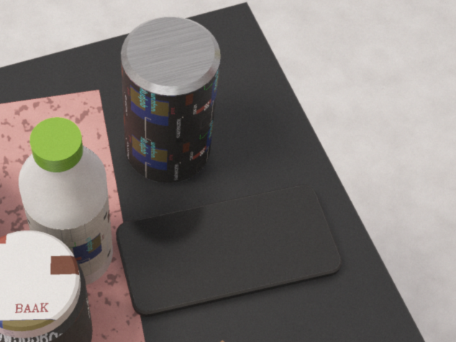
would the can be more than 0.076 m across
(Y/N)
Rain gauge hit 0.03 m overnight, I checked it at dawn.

N

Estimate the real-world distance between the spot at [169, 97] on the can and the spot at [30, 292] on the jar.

0.154 m

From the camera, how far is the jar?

0.515 m

